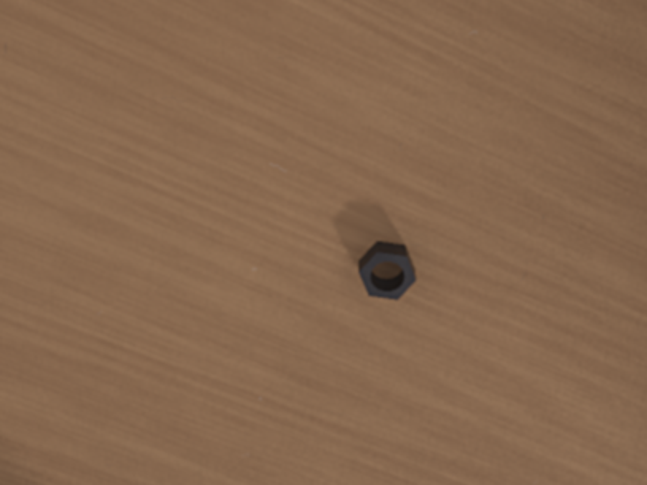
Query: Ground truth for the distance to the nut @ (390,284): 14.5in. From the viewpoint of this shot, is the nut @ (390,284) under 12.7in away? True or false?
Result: False
